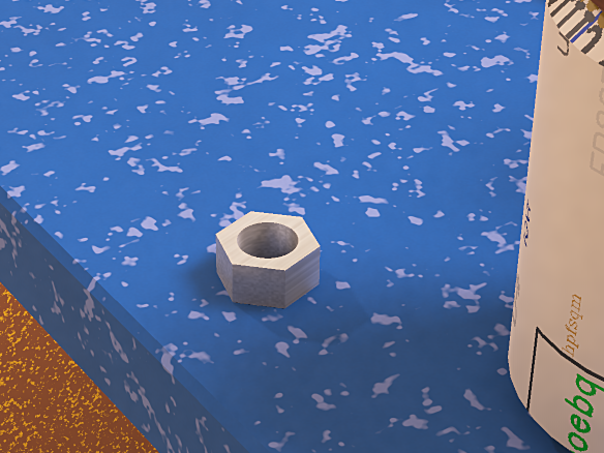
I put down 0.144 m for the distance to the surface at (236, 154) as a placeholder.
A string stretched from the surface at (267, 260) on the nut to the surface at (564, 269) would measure 0.076 m.
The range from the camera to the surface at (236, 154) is 0.394 m.
